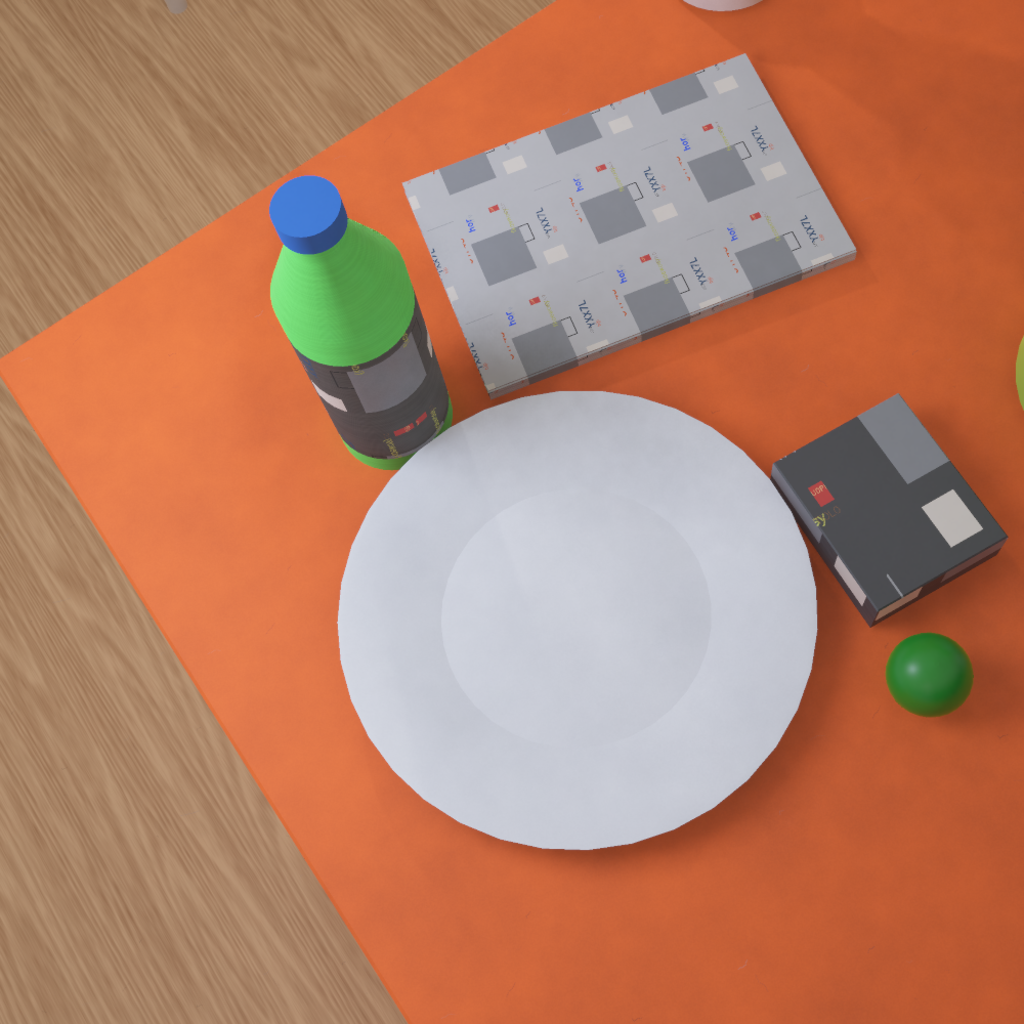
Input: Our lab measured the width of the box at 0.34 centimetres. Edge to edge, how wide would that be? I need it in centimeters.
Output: It looks closer to 7.8 centimetres, so I'd double-check that 0.34 centimetres.
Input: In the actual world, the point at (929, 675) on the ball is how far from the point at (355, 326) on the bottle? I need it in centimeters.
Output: approx. 30.4 centimetres
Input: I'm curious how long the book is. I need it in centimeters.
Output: approx. 21.5 centimetres
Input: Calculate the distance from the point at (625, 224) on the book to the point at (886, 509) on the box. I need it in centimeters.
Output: approx. 22.2 centimetres
